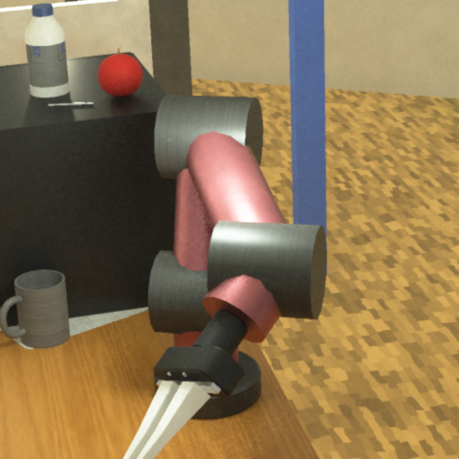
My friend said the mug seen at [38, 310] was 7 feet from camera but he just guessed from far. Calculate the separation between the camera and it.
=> roughly 6 feet
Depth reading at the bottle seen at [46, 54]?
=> roughly 6 feet
